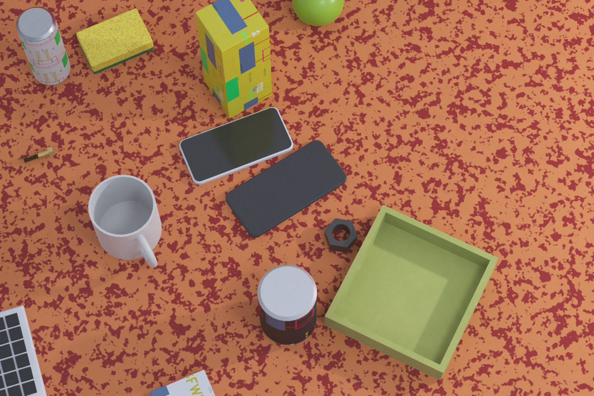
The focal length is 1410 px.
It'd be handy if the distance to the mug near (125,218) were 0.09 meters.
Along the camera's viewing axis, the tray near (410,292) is 1.86 meters out.
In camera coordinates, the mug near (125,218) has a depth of 1.9 meters.
